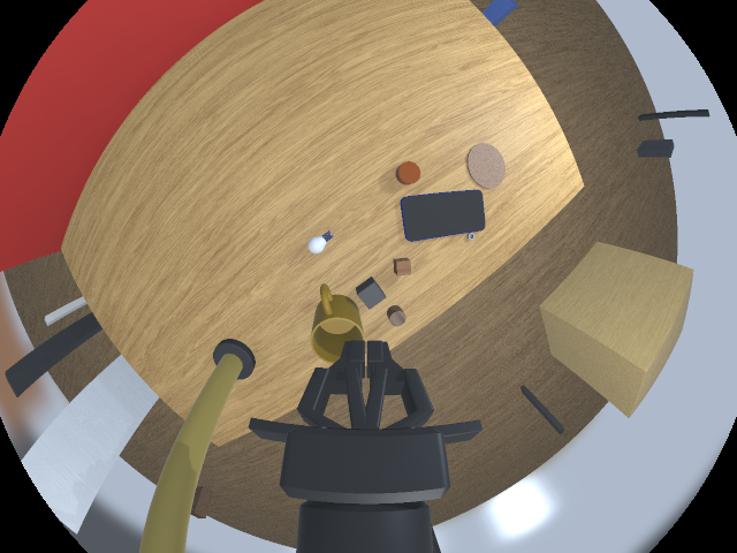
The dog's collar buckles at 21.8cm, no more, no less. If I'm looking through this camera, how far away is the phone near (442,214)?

About 40cm.

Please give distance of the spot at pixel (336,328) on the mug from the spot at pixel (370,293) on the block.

About 10.1cm.

